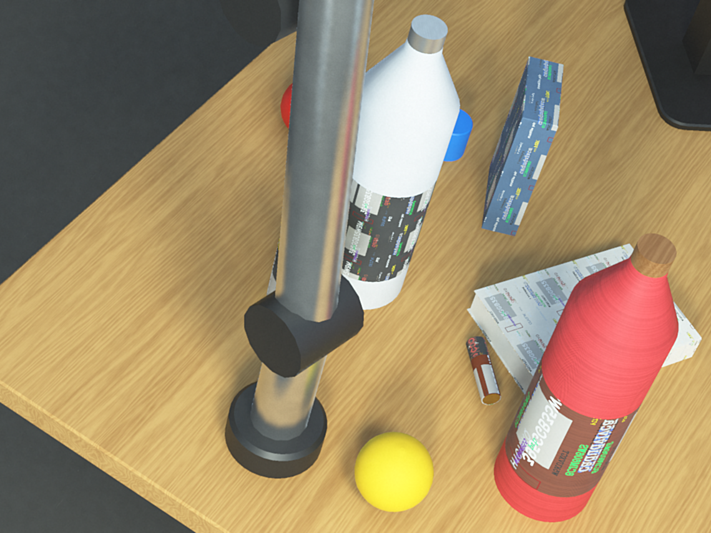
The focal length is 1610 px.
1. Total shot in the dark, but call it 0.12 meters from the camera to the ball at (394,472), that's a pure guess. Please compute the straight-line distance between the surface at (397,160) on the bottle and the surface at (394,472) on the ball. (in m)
About 0.26 meters.
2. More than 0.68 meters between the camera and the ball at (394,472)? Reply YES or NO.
YES.
